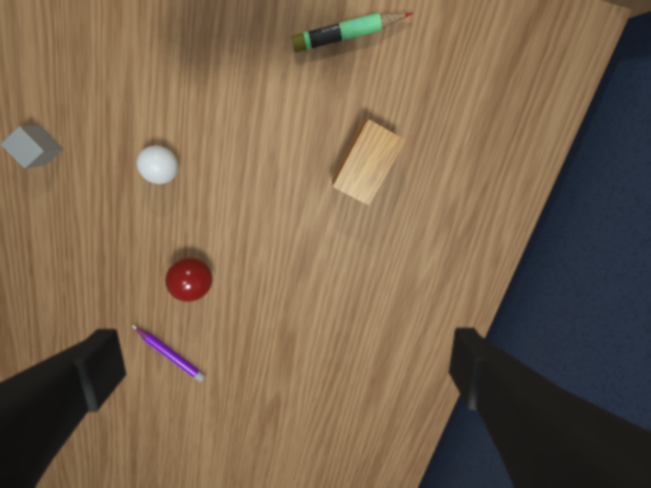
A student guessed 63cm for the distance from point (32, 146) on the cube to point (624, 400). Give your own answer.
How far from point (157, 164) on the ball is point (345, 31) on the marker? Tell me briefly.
roughly 24.5cm
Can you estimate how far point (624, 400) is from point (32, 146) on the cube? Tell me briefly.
Just about 66.1cm.
